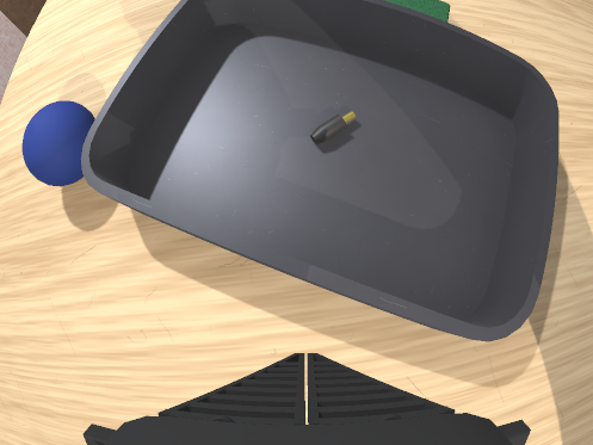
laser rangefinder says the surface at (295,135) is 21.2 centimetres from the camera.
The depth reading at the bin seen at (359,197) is 19.9 centimetres.
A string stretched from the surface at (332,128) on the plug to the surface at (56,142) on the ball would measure 18.8 centimetres.
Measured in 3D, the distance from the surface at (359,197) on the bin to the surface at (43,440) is 34.8 centimetres.
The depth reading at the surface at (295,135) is 21.2 centimetres.
